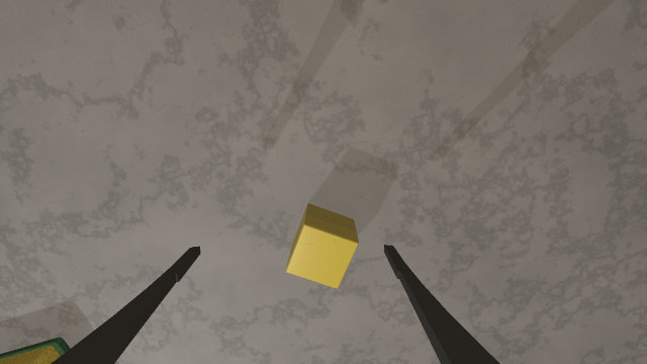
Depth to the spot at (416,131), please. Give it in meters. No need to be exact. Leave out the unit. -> 0.16
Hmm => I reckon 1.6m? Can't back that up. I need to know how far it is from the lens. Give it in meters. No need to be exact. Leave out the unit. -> 0.16
